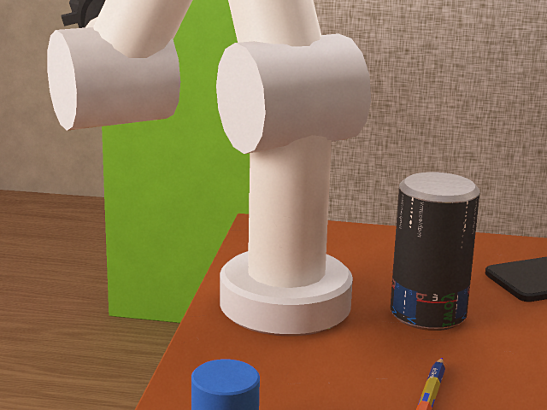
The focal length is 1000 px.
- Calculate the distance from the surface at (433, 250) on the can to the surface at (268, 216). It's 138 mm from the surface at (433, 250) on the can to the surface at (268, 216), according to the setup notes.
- 138 mm
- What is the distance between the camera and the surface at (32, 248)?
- ~2878 mm
